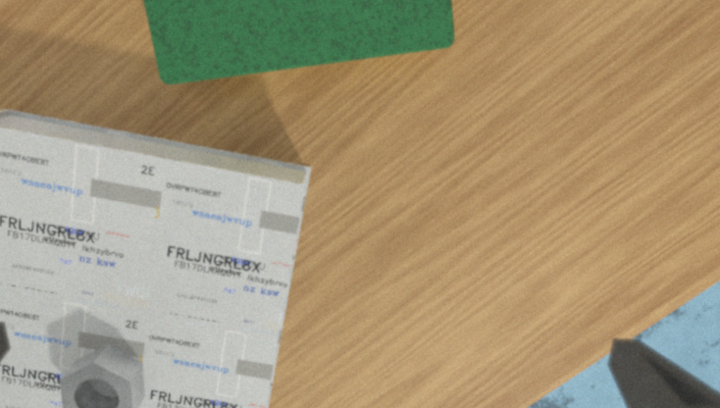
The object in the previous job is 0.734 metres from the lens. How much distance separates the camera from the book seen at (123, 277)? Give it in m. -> 0.228
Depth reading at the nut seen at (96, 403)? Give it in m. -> 0.235
